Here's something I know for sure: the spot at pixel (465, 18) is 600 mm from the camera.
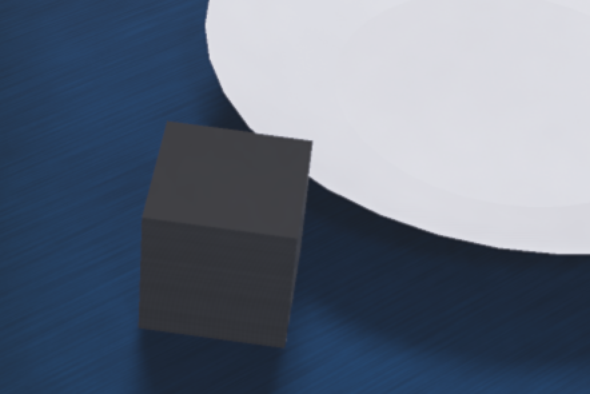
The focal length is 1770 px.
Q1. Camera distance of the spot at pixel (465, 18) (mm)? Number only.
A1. 600

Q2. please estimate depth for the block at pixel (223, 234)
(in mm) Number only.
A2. 457

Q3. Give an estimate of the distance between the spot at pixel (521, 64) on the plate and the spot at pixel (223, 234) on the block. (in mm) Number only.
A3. 164

